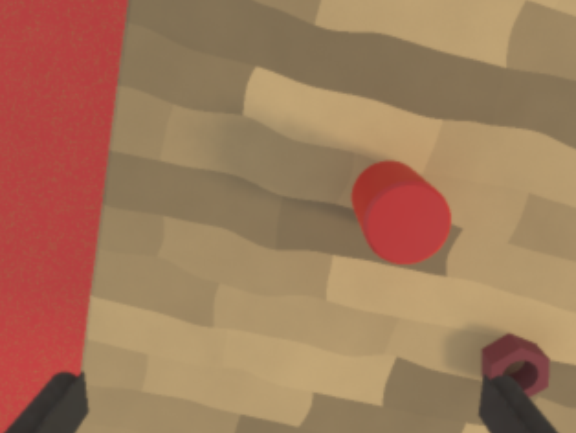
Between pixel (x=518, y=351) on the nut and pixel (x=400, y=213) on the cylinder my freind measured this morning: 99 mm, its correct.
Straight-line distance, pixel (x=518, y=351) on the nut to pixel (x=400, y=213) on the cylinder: 99 mm.
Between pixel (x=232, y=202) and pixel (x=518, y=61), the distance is 127 mm.
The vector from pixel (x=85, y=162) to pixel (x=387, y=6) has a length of 874 mm.
